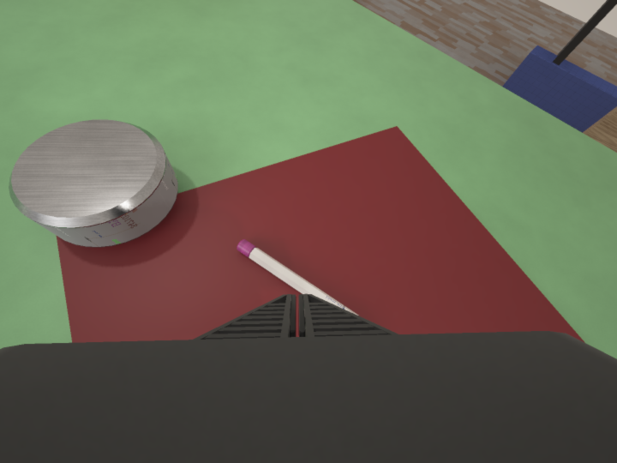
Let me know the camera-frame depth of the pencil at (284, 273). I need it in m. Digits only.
0.174

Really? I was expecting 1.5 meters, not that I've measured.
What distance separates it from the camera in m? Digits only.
0.174

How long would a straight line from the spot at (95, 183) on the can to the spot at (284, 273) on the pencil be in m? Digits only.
0.125

